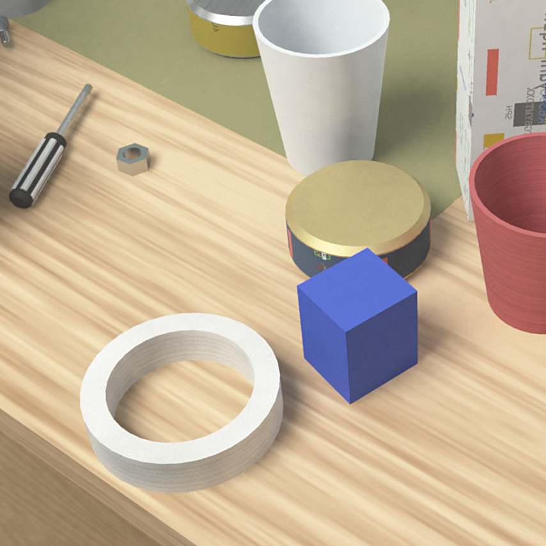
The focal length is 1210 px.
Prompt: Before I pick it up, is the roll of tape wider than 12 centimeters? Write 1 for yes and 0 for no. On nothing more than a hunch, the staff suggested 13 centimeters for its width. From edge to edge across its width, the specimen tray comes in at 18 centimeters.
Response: 0

